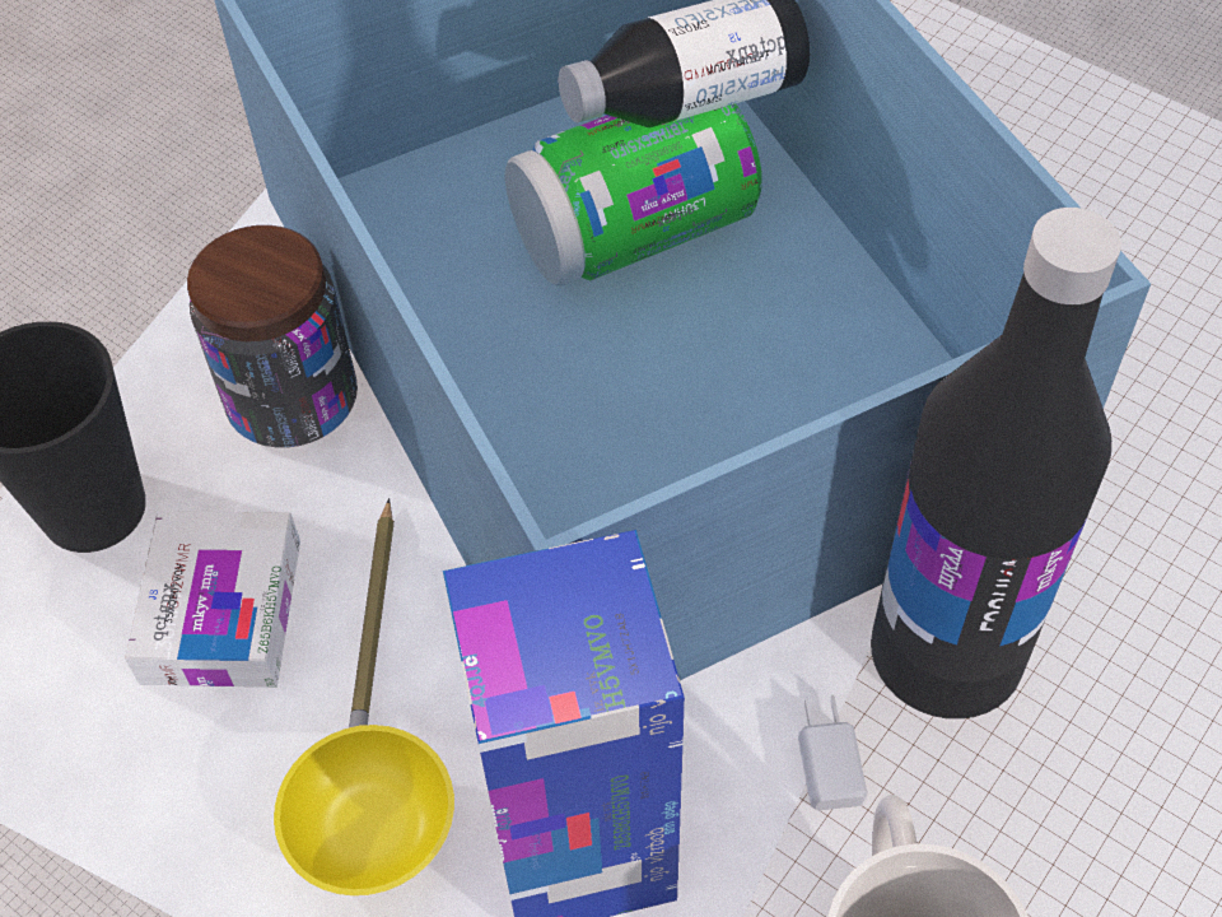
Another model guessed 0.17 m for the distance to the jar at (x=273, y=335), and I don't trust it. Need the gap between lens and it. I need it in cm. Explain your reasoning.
Actual size ≈ 12.0 cm
Opposite edges: (238, 230), (309, 442)
Apparent size = sqrt((309 - 238)^2 + (442 - 230)^2) = 224 px
Focal length ≈ 1640 px
Distance = focal length * actual size / apparent size = 1640 * 12.0 / 224 = 87.9 cm
